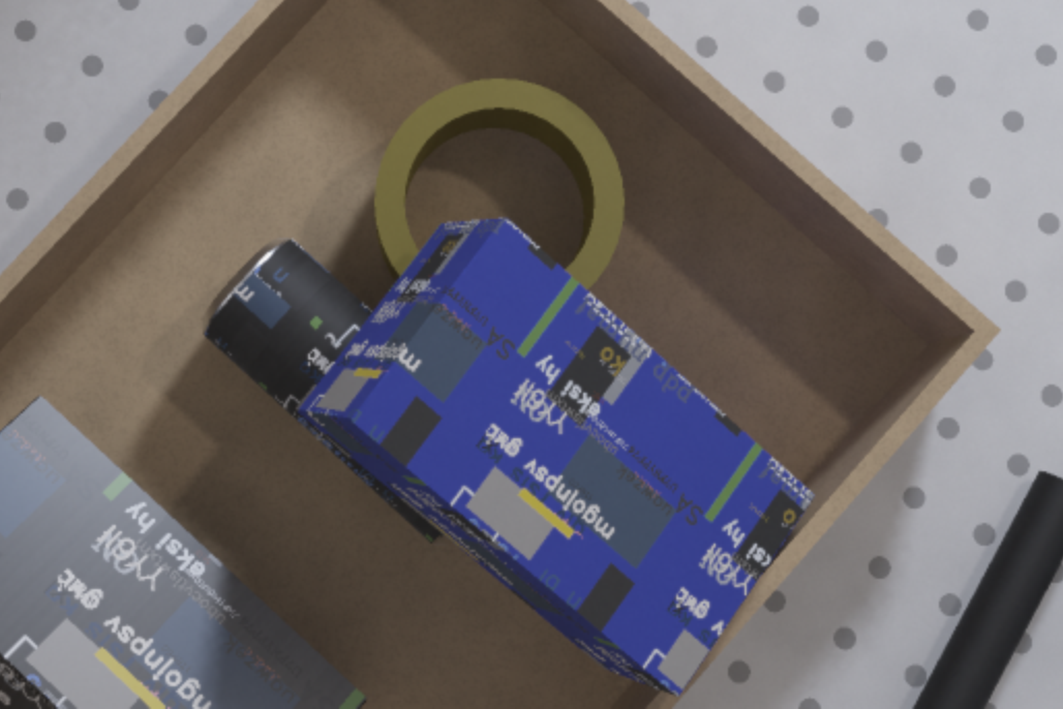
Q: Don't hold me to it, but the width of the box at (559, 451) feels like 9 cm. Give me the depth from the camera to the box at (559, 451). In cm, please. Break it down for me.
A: Physical span ≈ 10.4 cm
Opposite edges: (476, 559), (652, 350)
Span in the image = √((652 - 476)² + (559 - 350)²) = 273 px
Focal length ≈ 2120 px
Depth = focal length × physical span / span in the image = 2120 × 10.4 / 273 = 80.8 cm
